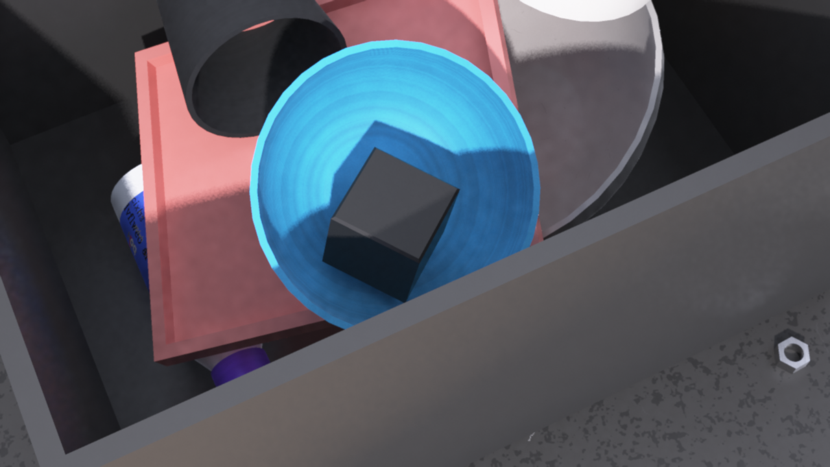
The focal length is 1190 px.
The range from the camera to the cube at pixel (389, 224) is 0.49 m.
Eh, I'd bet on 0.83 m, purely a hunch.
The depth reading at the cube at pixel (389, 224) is 0.49 m.
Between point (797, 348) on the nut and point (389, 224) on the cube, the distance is 0.27 m.
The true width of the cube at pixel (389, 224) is 0.04 m.
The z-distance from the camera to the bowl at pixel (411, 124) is 0.55 m.
